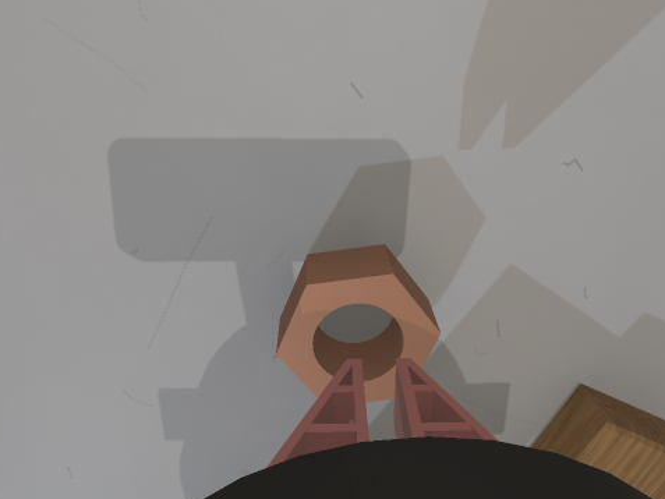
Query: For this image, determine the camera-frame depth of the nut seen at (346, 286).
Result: Approx. 154 mm
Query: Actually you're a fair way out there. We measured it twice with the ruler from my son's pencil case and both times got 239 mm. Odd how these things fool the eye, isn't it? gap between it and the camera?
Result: 239 mm
